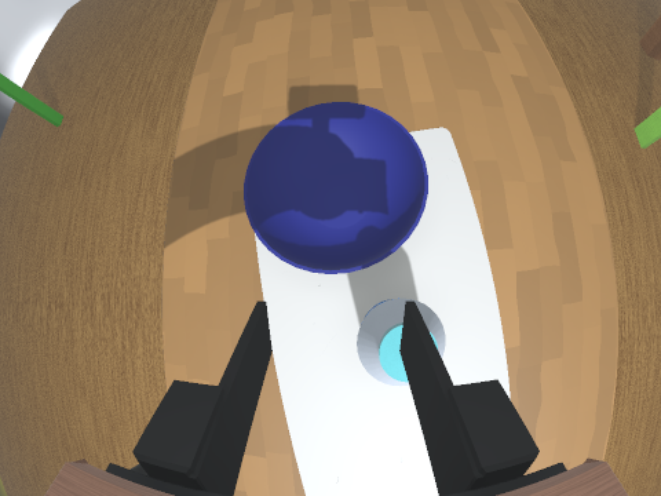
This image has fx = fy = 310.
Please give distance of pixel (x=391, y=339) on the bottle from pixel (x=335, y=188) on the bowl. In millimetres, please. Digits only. 182
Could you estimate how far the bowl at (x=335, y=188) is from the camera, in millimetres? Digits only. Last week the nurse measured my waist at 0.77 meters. 292
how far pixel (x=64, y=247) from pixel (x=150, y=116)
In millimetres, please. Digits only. 1048
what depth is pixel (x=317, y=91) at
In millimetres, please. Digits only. 323
